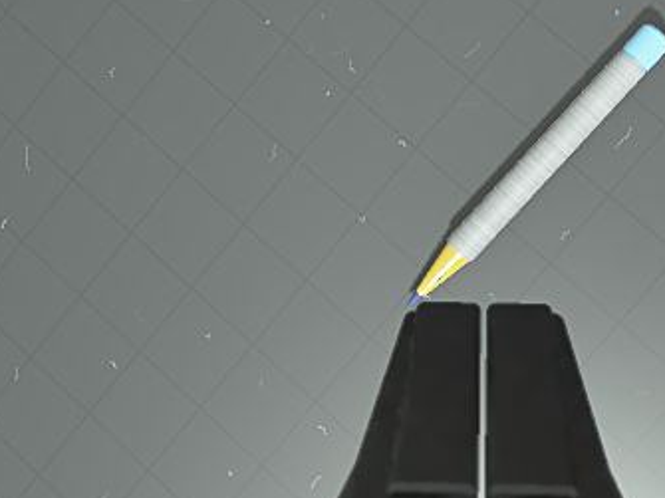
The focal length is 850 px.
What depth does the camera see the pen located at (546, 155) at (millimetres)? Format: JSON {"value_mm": 229}
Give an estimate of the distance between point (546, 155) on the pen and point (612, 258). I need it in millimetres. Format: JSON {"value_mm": 36}
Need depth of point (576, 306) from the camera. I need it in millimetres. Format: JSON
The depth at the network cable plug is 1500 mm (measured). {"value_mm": 240}
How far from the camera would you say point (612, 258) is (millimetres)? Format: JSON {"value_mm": 236}
